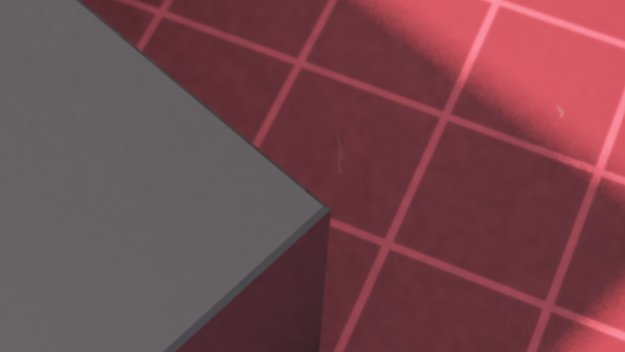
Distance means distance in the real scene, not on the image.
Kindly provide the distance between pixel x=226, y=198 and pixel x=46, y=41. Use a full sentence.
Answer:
Between pixel x=226, y=198 and pixel x=46, y=41, the distance is 3.7 cm.
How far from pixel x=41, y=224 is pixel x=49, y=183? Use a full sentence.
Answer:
As the crow flies, pixel x=49, y=183 to pixel x=41, y=224 is 0.6 cm.
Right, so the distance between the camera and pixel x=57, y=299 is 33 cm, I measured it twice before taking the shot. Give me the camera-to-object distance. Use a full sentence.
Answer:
Pixel x=57, y=299 sits 33 cm from the camera.
